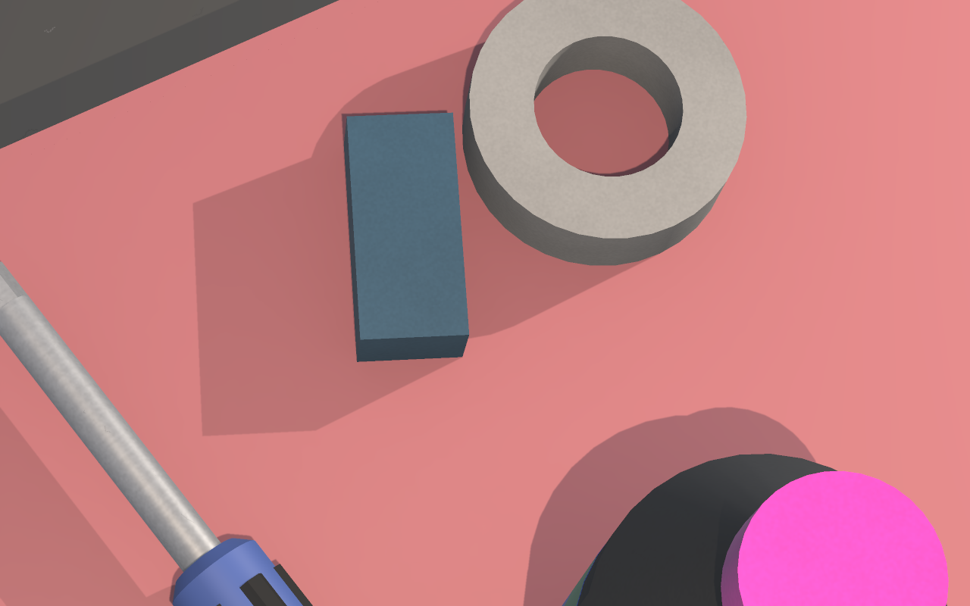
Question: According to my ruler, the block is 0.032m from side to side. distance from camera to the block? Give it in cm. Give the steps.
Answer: Physical size = 3.2 cm, as given
Opposite edges: (349, 240), (462, 233)
Apparent size = sqrt((462 - 349)^2 + (240 - 233)^2) = 113 px
Focal length ≈ 2490 px
Depth = focal length * physical size / apparent size = 2490 * 3.2 / 113 = 70.5 cm
